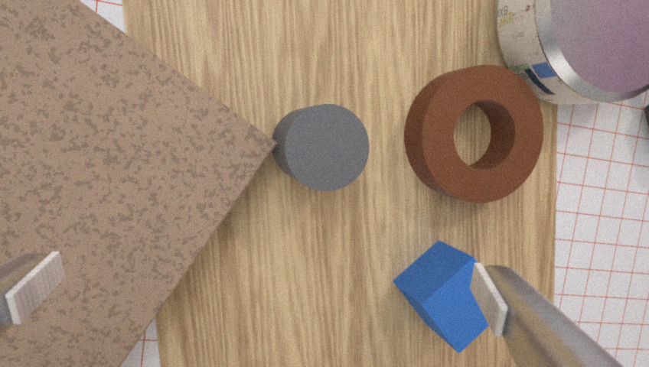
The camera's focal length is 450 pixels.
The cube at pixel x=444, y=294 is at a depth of 19.6 centimetres.
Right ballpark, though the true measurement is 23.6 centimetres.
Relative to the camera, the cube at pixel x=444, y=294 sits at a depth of 23.6 centimetres.
